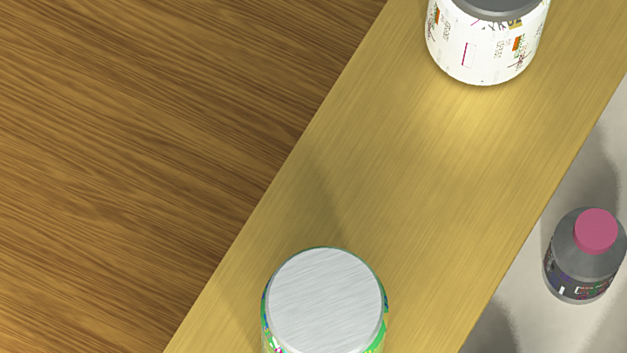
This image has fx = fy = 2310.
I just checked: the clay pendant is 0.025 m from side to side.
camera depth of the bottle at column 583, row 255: 1.6 m
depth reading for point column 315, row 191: 1.6 m
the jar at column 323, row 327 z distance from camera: 1.4 m
